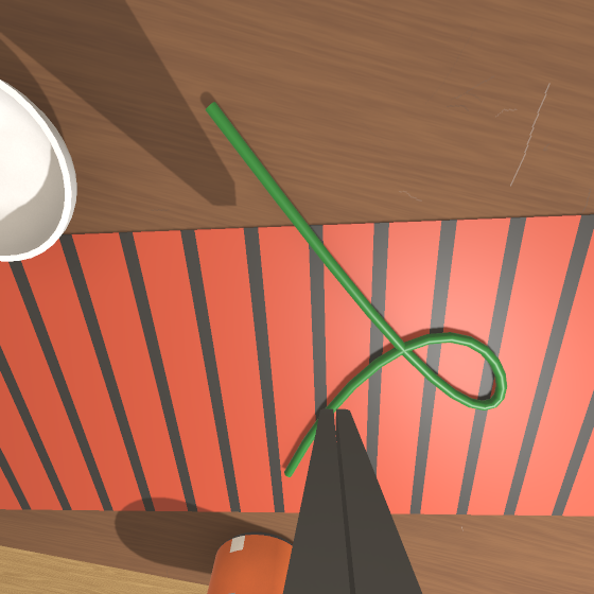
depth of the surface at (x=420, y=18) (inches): 6.3
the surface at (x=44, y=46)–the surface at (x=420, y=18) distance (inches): 6.6
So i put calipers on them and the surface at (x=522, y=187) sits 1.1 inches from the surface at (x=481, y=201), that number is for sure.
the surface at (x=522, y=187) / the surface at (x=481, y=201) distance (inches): 1.1
